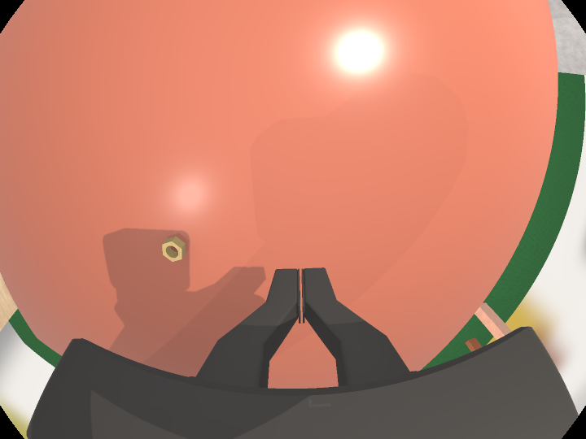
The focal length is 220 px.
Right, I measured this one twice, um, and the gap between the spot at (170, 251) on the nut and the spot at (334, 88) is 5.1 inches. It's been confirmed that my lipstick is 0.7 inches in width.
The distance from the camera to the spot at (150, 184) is 4 inches.
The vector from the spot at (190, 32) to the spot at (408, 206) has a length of 6.4 inches.
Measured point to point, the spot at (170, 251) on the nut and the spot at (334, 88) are 5.1 inches apart.
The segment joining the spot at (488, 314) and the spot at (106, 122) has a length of 97.4 inches.
